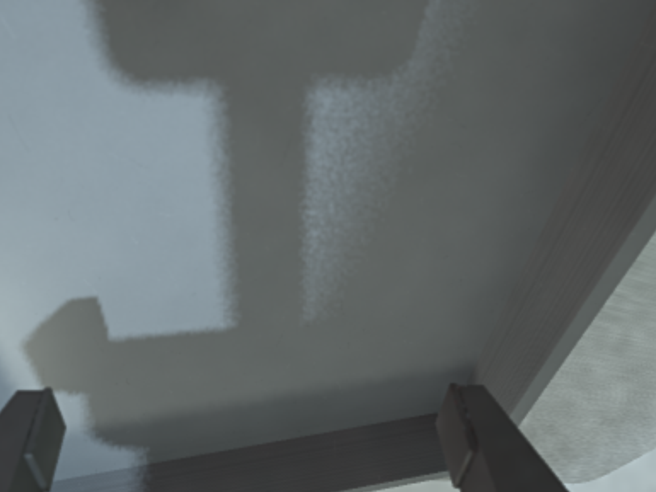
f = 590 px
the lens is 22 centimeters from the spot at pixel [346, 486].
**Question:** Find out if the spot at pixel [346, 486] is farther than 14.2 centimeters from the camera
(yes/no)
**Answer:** yes

